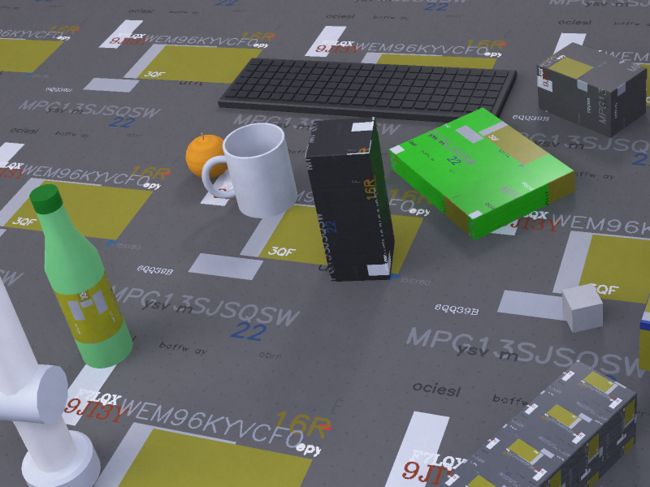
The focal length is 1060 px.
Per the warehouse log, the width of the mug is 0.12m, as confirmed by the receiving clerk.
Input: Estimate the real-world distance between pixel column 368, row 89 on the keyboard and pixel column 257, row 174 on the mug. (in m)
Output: Roughly 0.31m
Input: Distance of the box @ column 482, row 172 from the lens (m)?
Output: Roughly 1.36m
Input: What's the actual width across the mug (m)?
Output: 0.12m
